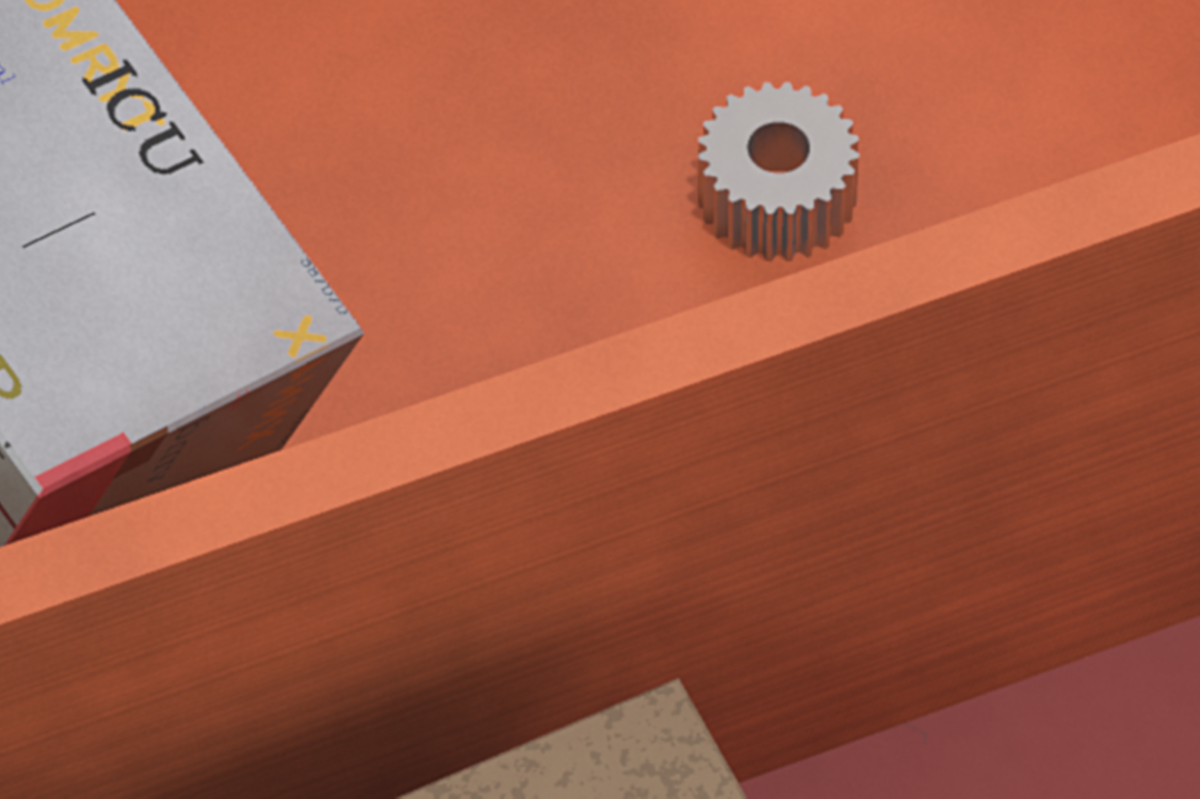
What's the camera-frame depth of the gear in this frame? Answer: About 106.5 centimeters.
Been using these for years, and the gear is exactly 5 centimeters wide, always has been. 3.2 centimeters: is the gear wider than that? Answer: Yes.
